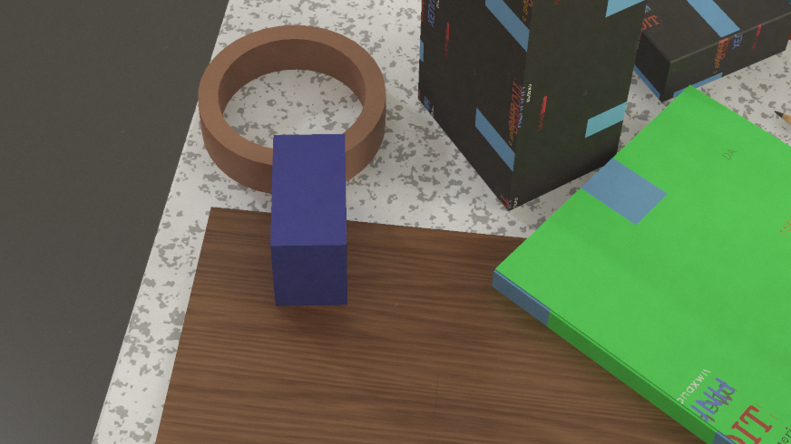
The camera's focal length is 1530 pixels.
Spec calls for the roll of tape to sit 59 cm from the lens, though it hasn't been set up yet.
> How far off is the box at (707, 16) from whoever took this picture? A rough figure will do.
81 cm
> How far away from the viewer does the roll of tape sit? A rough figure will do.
82 cm
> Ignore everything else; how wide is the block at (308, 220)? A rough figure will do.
3 cm
